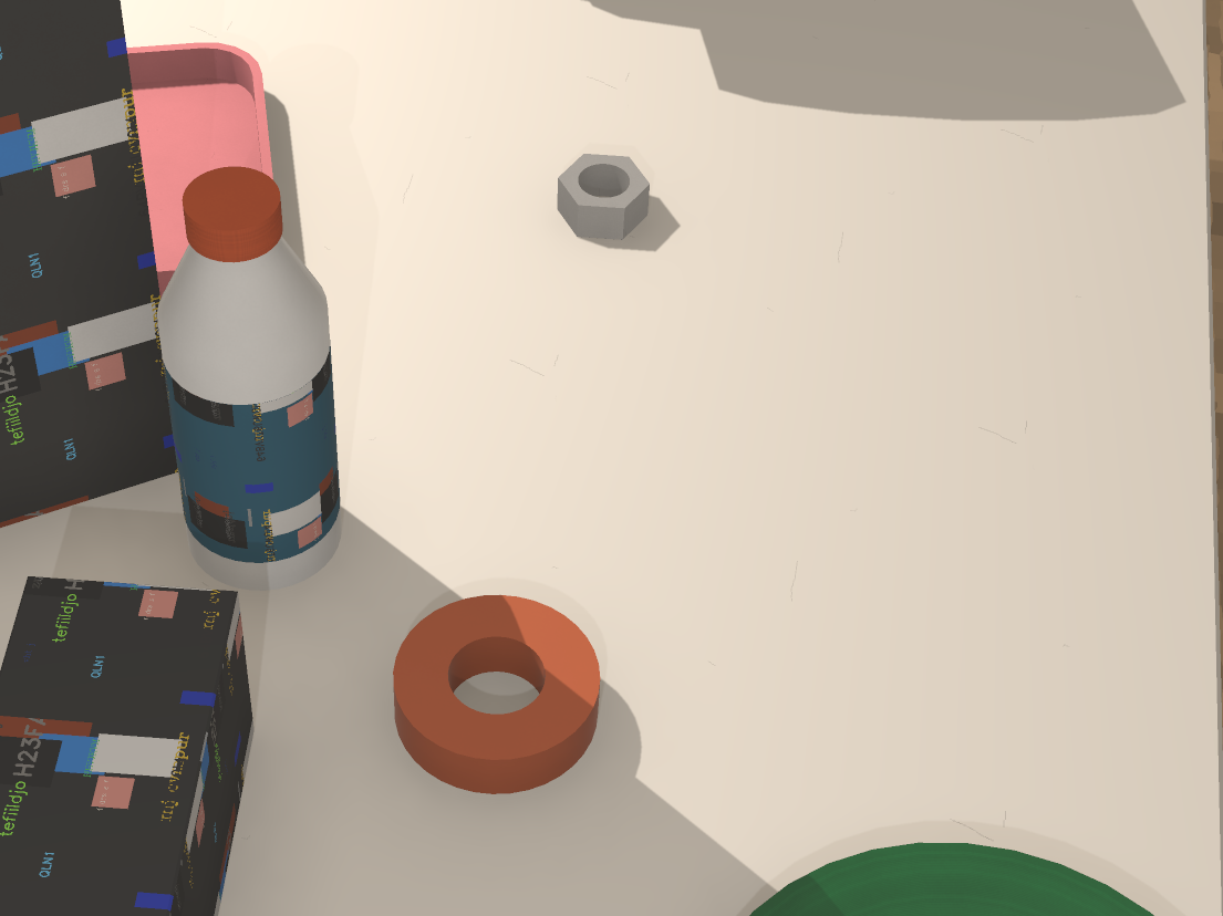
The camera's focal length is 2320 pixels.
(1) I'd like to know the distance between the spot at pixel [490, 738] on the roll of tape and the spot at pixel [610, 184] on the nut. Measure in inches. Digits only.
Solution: 11.5
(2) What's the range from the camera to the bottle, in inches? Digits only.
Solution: 28.9
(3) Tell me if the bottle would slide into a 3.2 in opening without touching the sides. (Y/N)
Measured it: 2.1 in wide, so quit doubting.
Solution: Y.
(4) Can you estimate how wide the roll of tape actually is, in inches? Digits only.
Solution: 2.6
